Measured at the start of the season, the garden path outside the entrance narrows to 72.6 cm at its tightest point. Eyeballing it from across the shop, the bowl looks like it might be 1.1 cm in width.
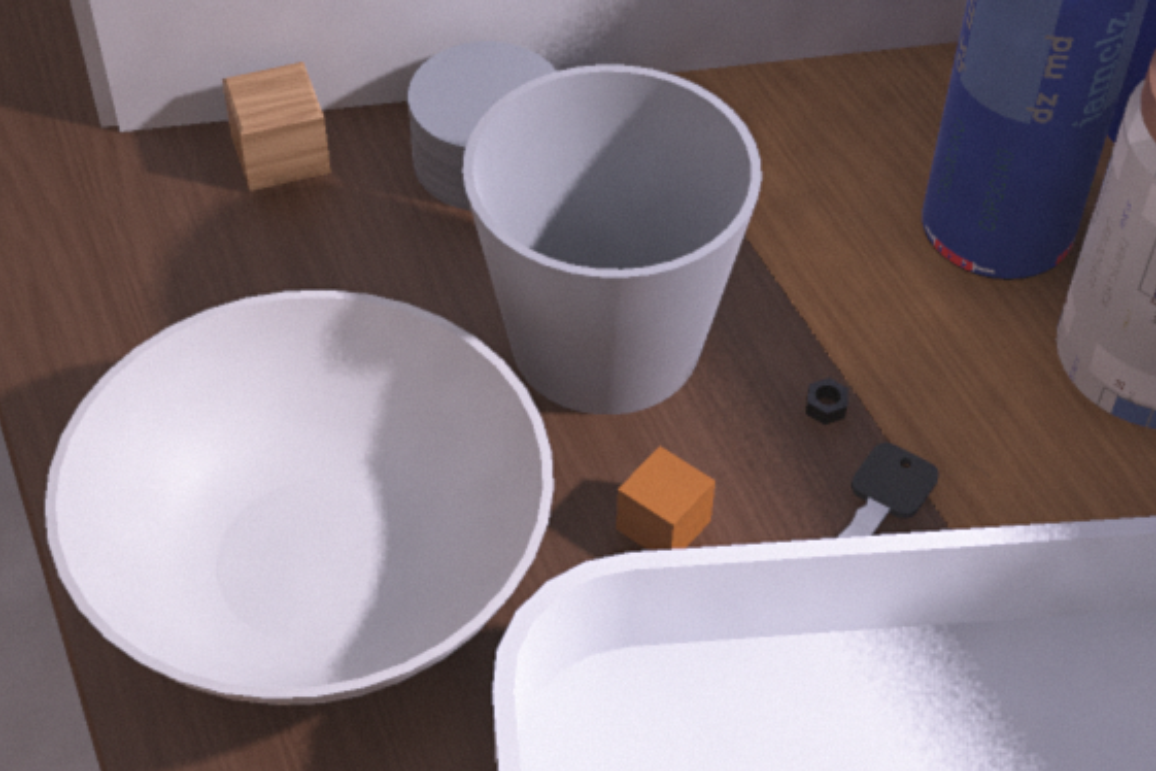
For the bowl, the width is 14.4 cm.
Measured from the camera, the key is 62.6 cm away.
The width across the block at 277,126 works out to 3.2 cm.
